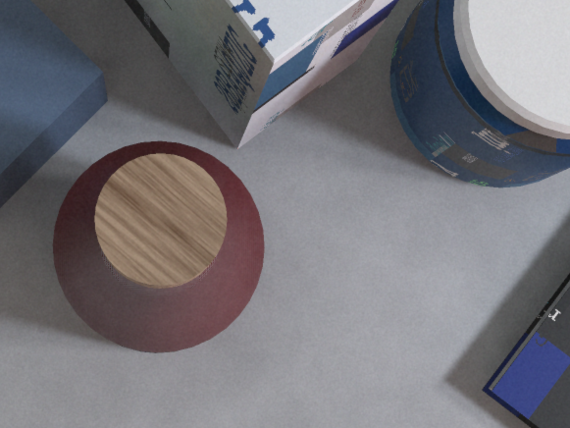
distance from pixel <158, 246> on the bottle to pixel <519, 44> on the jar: 0.162 m
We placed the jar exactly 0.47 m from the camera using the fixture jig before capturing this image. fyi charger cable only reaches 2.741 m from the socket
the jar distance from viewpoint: 0.47 m
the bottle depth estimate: 0.364 m
